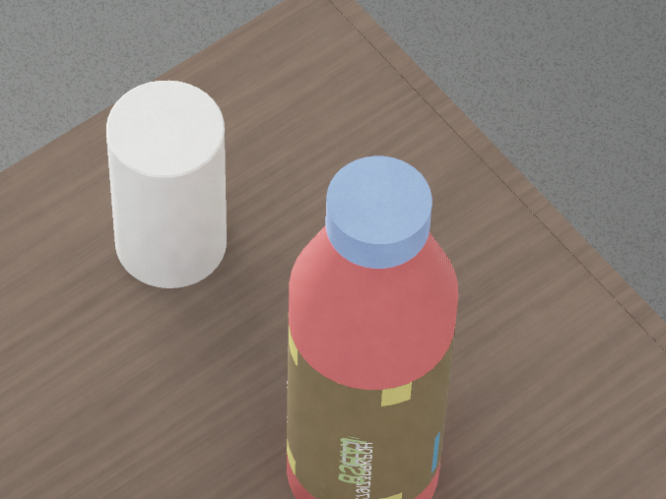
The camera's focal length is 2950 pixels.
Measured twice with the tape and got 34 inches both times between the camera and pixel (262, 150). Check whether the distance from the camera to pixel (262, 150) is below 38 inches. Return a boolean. True
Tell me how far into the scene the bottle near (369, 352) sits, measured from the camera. ~28 inches
